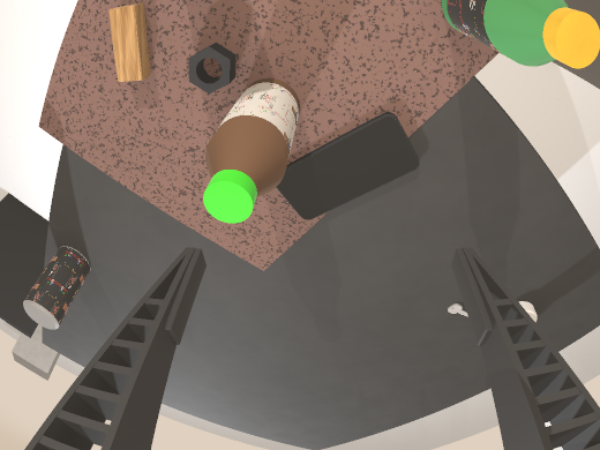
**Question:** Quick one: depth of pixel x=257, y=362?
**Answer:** 25.2 inches

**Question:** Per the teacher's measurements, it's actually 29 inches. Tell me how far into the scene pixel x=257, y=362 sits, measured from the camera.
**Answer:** 29 inches

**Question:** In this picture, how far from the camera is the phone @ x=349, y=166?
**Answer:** 15.6 inches

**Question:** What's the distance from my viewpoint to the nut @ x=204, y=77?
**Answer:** 13.3 inches

